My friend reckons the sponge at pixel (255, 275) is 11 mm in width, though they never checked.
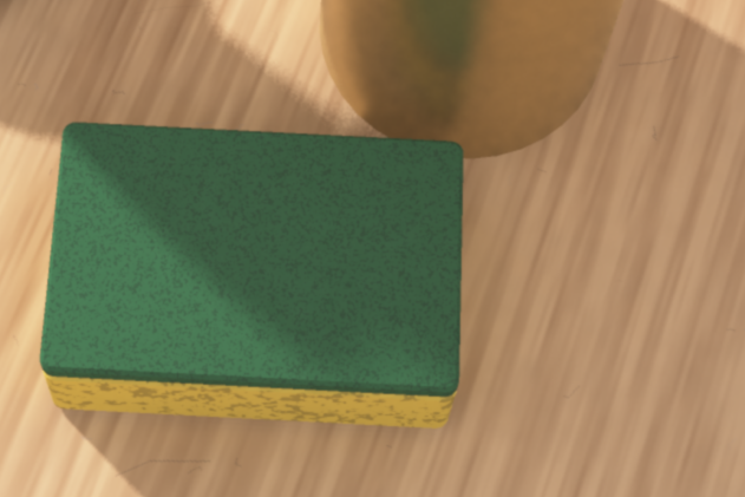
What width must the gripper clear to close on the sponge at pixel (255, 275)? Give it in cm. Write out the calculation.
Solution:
Distance from the camera ~ 49.1 cm
Opposite edges: (50, 264), (460, 285)
Apparent size = sqrt((460 - 50)**2 + (285 - 264)**2) = 411 px
Focal length ~ 2050 px
Physical size = distance from the camera * apparent size / focal length = 49.1 * 411 / 2050 = 9.8 cm
